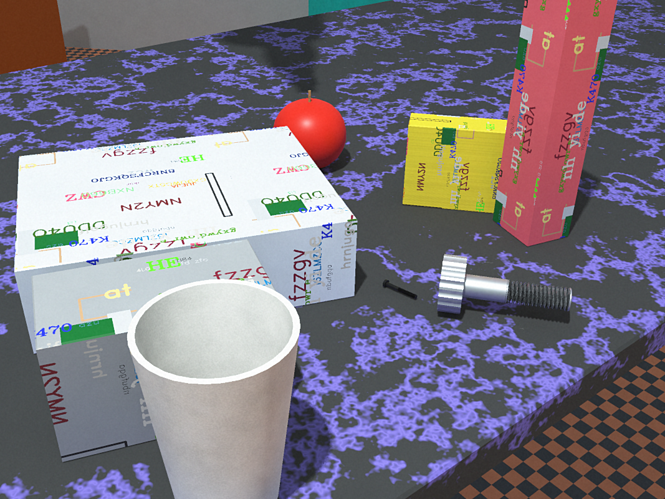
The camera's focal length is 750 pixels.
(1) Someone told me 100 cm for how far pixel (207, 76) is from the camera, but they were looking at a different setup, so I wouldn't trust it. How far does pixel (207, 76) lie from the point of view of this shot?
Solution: about 91.8 cm
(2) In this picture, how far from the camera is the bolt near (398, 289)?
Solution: about 52.4 cm
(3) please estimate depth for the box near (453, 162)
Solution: about 61.1 cm
